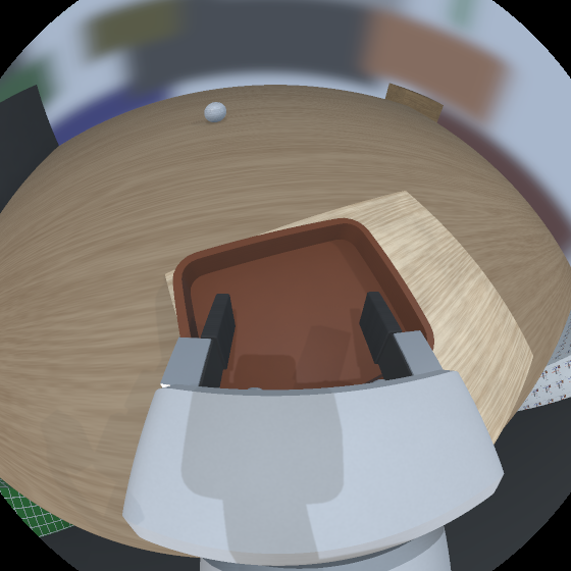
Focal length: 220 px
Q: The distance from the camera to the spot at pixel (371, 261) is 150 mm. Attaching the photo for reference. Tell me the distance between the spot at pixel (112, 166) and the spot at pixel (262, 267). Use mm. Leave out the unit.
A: 344
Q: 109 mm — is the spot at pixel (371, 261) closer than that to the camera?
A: No.
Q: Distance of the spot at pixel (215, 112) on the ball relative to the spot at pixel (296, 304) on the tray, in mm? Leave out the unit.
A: 383
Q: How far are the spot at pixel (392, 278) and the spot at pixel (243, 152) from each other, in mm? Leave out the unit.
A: 242
